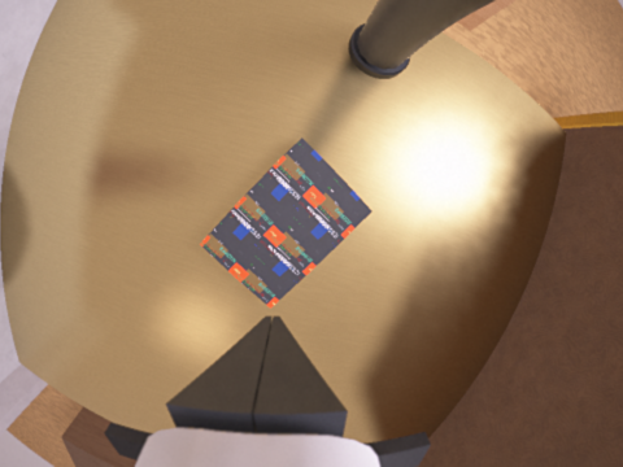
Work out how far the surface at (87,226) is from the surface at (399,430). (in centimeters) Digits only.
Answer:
74.8
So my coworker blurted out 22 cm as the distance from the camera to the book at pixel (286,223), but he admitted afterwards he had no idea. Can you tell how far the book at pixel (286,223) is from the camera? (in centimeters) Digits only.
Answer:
33.7
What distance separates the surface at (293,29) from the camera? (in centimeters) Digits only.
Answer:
31.1
